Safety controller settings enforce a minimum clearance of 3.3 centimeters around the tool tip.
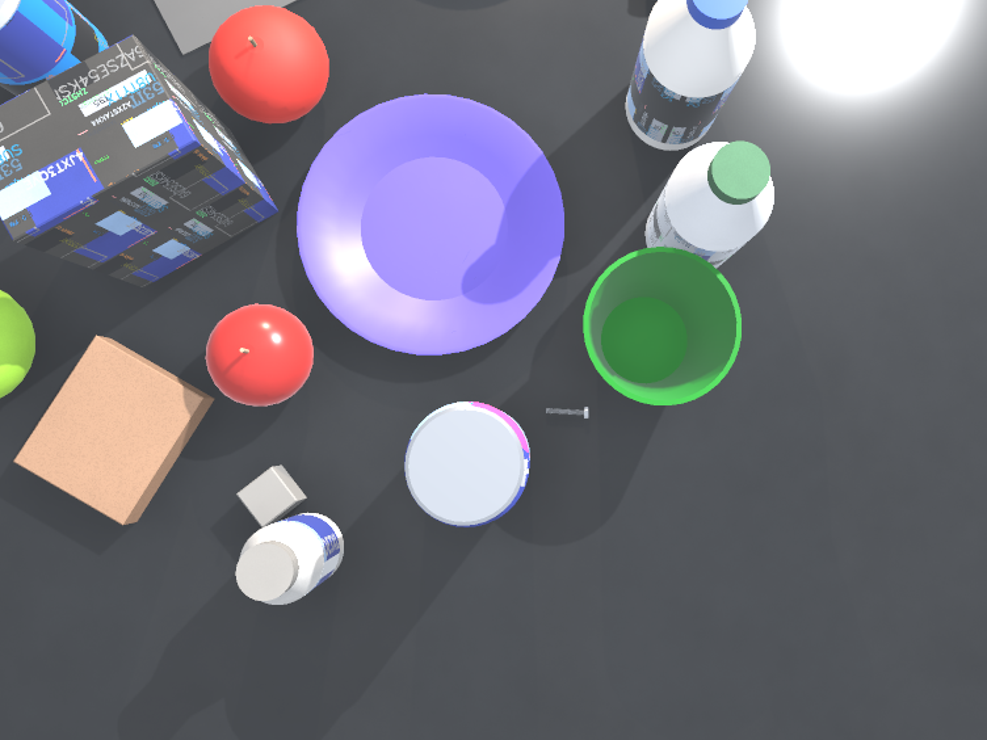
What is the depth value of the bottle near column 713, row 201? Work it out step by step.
Physical size ≈ 5.7 cm
Endpoints: (668, 180), (761, 226)
Size in pixels = sqrt((761 - 668)^2 + (226 - 180)^2) = 104 px
Focal length ≈ 980 px
Distance from the camera = focal length * physical size / size in pixels = 980 * 5.7 / 104 = 53.7 cm
